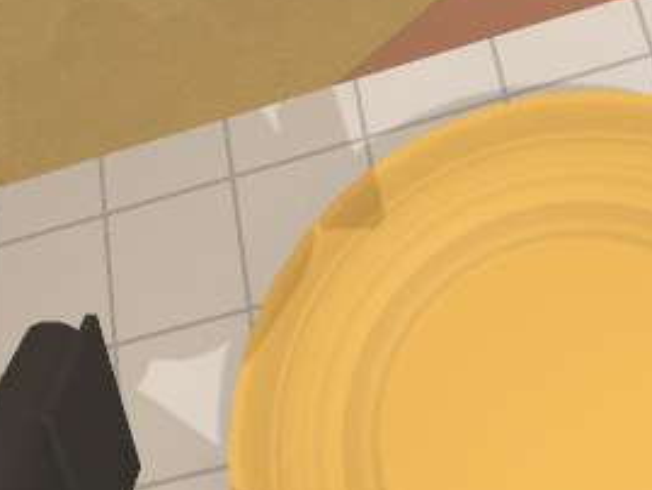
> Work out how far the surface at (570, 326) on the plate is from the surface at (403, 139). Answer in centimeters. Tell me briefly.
About 9.2 cm apart.
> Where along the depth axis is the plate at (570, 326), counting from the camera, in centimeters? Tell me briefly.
About 28.6 cm.
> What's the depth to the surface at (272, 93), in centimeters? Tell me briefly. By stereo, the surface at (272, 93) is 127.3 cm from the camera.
According to the information above, 127.3 cm.
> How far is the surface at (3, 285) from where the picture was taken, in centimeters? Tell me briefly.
36.2 cm from the camera.
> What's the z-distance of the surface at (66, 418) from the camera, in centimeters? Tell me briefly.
Depth: 9.2 cm.
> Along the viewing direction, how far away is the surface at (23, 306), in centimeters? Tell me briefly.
That's 35.6 cm.
